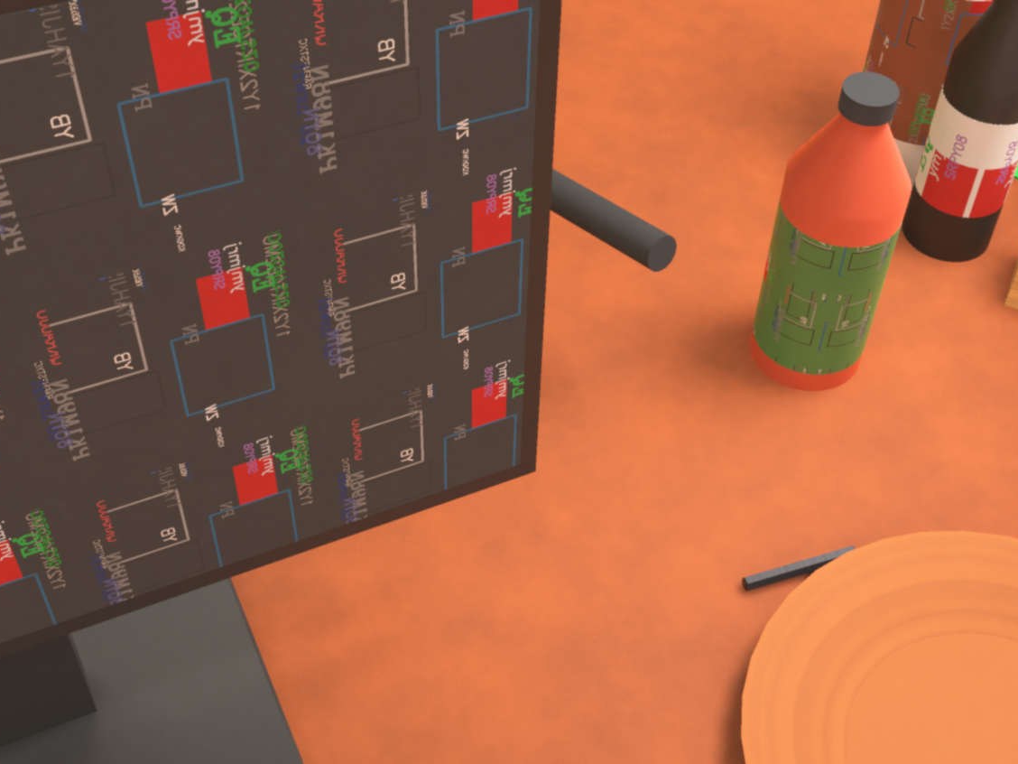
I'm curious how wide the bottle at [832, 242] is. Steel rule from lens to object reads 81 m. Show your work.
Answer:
81 m can't be right, so I'll go by the picture.
Depth ~ 81.1 cm
Edges: (776, 216), (895, 245)
Size in pixels = sqrt((895 - 776)**2 + (245 - 216)**2) = 122 px
Focal length ~ 1440 px
Actual size = depth * size in pixels / focal length = 81.1 * 122 / 1440 = 6.9 cm
